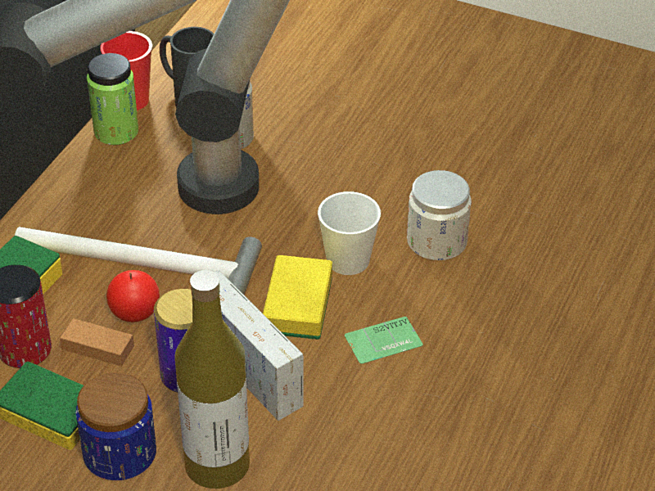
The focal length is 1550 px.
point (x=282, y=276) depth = 1.98 m
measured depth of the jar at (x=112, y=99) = 2.15 m
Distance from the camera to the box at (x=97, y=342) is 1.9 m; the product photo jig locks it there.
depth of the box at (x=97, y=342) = 1.9 m
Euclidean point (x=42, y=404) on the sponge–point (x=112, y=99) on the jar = 0.51 m
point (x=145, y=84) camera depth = 2.24 m
